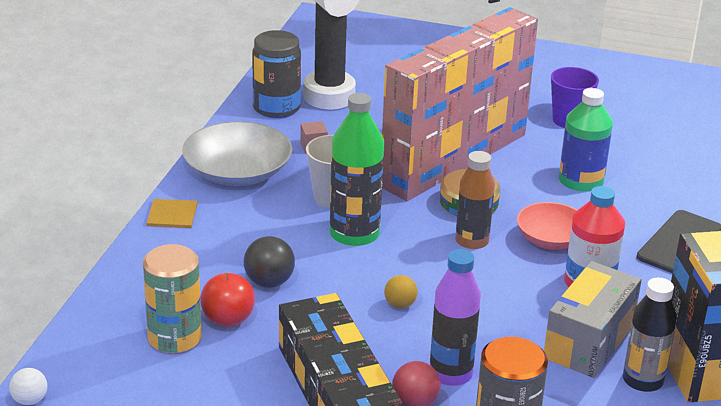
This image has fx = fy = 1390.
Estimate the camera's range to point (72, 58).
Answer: 4.05 meters
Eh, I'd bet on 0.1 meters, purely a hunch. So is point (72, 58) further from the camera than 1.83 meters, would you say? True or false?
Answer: true
